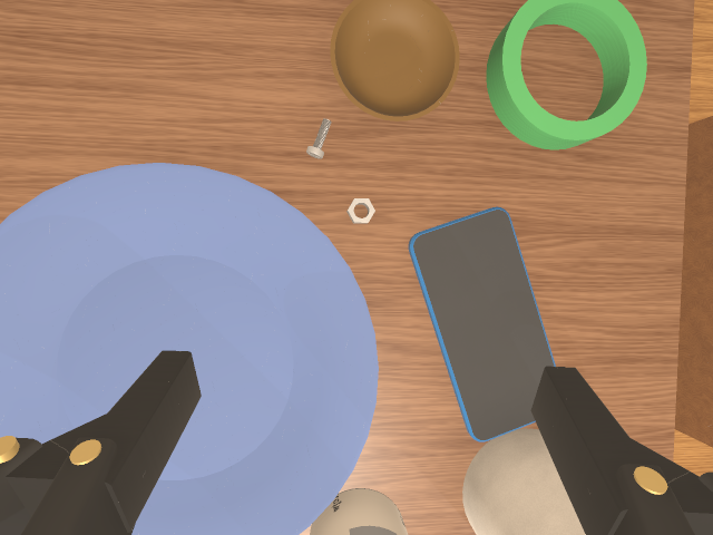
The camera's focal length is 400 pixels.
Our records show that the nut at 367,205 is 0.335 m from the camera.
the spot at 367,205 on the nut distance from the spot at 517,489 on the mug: 0.25 m
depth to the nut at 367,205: 0.335 m
